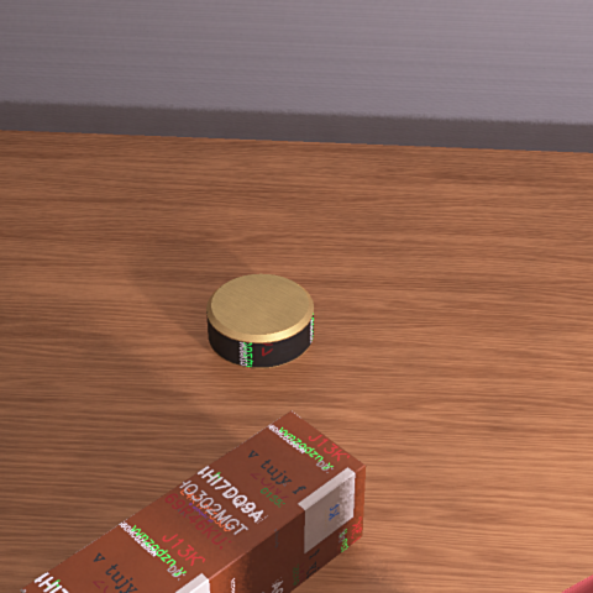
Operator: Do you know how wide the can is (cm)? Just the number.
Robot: 8
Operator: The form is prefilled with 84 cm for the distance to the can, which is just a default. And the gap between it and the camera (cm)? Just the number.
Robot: 91
